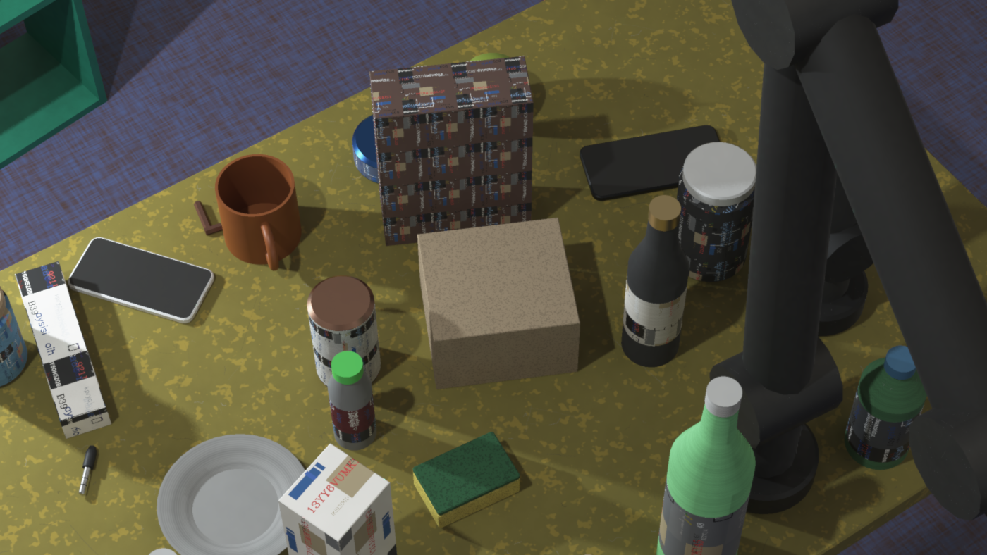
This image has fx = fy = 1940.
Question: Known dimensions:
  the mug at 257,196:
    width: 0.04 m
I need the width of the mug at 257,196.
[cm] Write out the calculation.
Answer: Real span ≈ 4.0 cm (as stated)
So the width is 4.0 cm.
